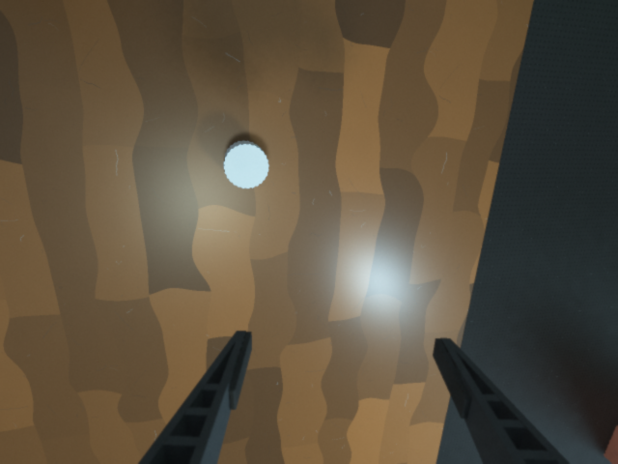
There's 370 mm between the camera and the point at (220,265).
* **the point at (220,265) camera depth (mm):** 370
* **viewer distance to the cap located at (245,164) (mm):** 315
